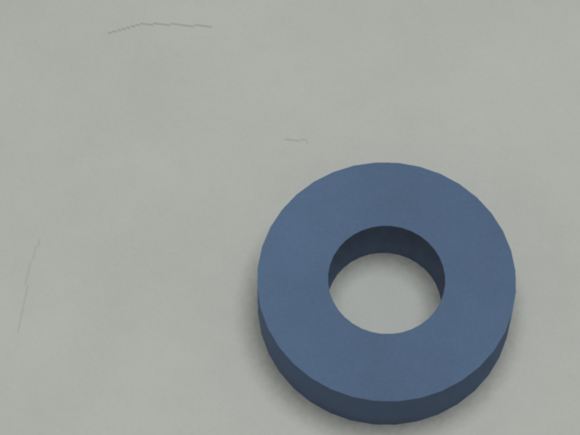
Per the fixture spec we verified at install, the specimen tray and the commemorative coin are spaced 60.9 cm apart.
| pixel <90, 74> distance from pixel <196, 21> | 3.5 cm. |
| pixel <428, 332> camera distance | 66.5 cm. |
